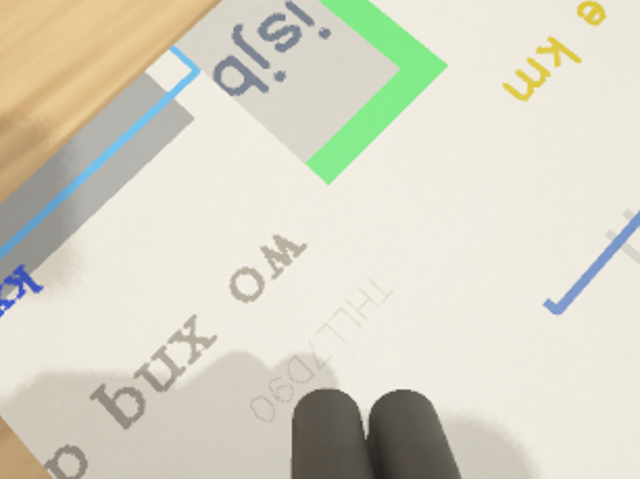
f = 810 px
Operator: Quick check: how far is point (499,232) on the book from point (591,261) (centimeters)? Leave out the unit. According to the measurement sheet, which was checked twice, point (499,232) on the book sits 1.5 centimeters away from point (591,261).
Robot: 1.5
